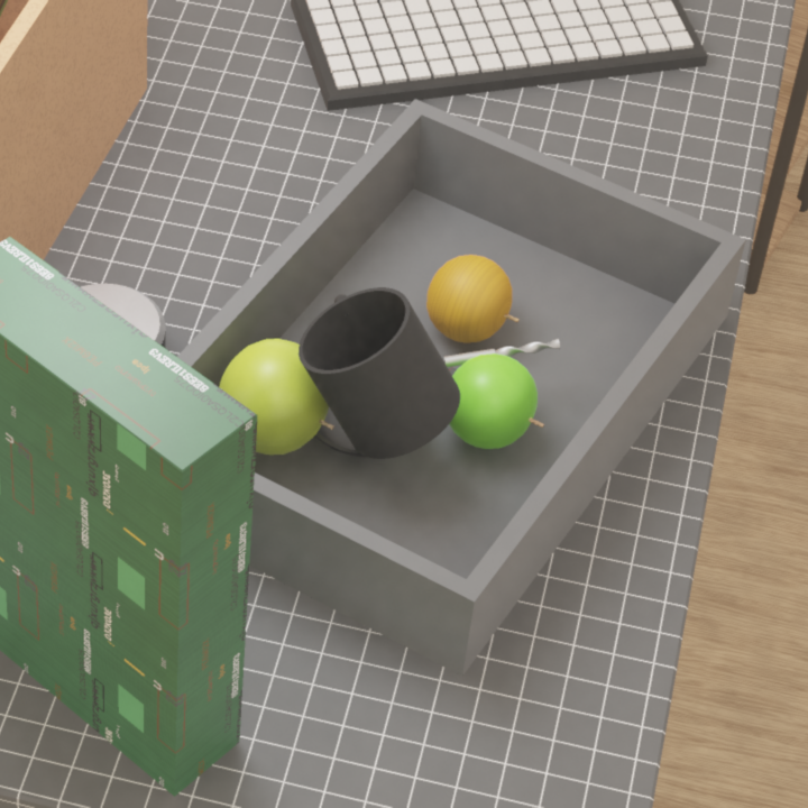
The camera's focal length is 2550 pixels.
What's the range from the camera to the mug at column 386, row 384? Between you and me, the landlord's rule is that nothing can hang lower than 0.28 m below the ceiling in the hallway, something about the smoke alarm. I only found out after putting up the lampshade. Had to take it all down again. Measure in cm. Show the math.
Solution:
Physical size ≈ 11.2 cm
Edge pixels: (334, 299), (425, 444)
Size in the image = √((425 − 334)² + (444 − 299)²) = 171 px
Depth = focal length × physical size ÷ size in the image = 2550 × 11.2 ÷ 171 = 167.0 cm
